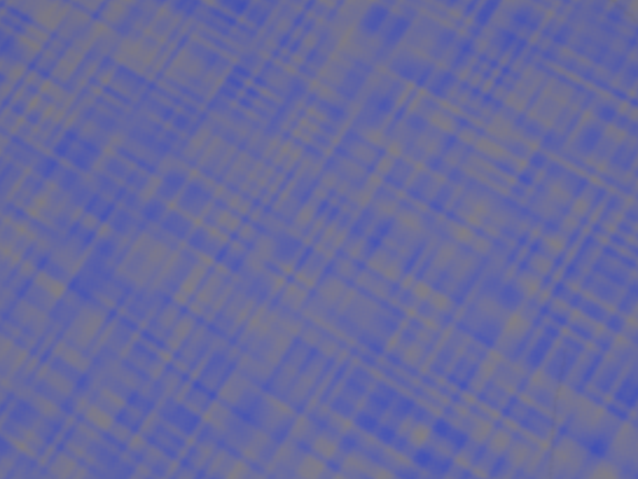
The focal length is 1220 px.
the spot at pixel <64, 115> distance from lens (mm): 267
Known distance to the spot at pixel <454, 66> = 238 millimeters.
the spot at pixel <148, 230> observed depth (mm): 244
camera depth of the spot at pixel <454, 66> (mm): 238
